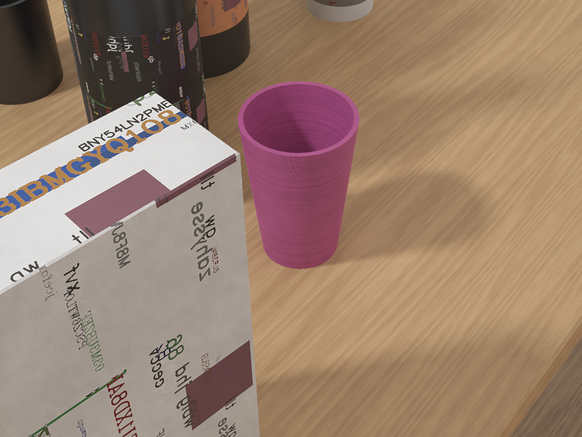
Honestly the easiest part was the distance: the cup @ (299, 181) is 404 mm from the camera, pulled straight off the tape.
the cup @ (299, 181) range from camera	404 mm
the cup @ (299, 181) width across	47 mm
